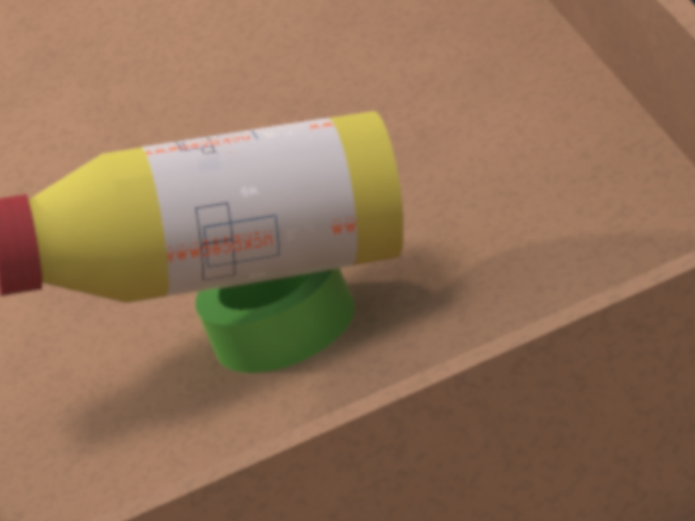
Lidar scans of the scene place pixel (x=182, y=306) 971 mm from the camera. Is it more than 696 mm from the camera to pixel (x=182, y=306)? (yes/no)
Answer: Yes.
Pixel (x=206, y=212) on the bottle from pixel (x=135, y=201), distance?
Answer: 22 mm.
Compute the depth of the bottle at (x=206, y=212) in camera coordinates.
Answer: 880 mm.
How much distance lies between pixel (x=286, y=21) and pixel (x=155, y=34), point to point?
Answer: 62 mm.
